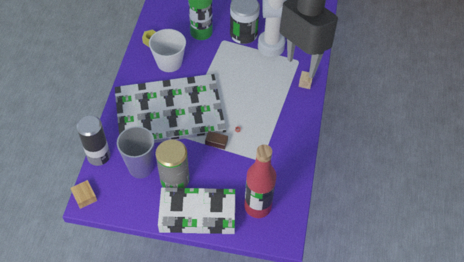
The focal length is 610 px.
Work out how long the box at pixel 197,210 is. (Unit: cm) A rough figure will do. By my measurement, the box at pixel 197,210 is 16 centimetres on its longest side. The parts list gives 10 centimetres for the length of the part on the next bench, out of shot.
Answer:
16 centimetres
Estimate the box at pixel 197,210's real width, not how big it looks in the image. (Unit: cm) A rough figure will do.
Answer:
about 10 centimetres
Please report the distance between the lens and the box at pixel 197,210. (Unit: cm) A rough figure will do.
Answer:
about 130 centimetres
